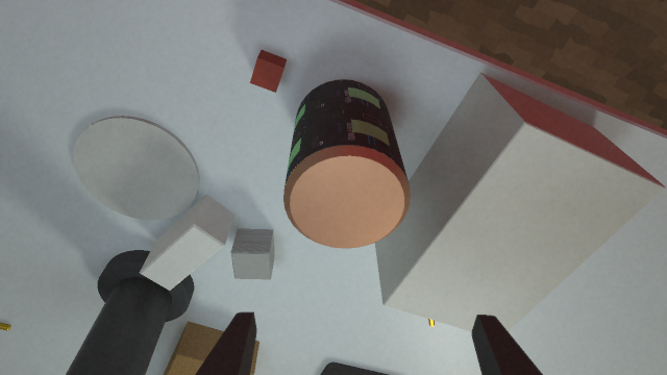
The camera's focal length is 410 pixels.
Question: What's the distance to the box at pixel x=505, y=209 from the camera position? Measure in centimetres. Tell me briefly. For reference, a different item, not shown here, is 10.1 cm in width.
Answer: Its depth is about 26.9 cm.

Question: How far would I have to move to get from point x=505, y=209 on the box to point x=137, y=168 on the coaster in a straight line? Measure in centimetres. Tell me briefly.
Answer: About 29 cm apart.

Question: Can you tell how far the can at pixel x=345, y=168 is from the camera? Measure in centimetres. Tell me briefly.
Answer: Around 22.2 cm.

